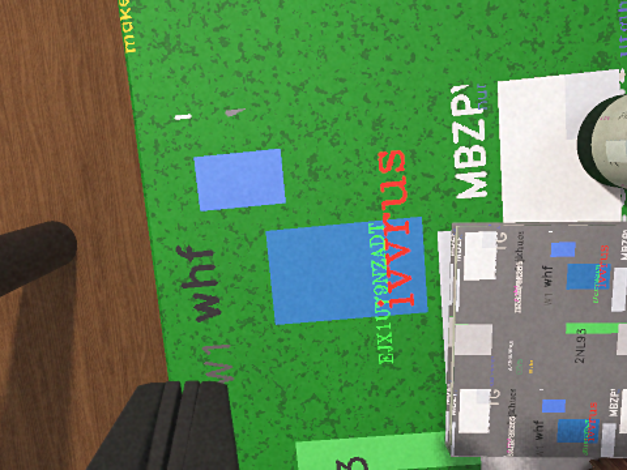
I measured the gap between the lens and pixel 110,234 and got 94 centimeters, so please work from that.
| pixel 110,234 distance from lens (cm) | 94 |
